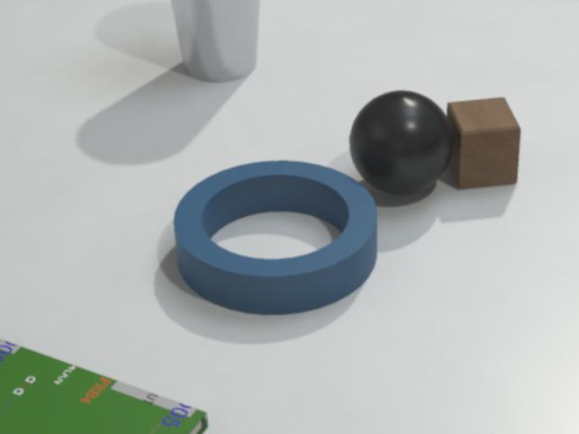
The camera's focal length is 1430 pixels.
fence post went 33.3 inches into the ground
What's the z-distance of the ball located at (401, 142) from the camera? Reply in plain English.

Measured from the camera, the ball located at (401, 142) is 29.5 inches away.

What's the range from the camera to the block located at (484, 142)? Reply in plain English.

The distance from the camera to the block located at (484, 142) is 30.4 inches.

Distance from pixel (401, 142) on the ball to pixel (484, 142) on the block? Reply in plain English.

A straight line from pixel (484, 142) on the block to pixel (401, 142) on the ball would be 2 inches long.

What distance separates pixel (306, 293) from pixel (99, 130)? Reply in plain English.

The Euclidean distance from pixel (306, 293) to pixel (99, 130) measures 8.6 inches.

